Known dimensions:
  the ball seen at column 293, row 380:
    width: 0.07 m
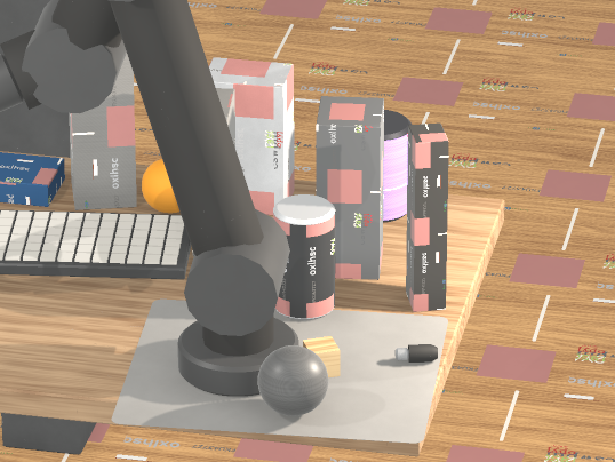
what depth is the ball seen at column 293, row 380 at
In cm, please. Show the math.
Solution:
Real size = 7.0 cm (given)
Edges: (258, 380), (327, 380)
Size in pixels = 327 - 258 = 69 px
Focal length ≈ 3750 px
Depth = focal length * real size / size in pixels = 3750 * 7.0 / 69 = 380.4 cm
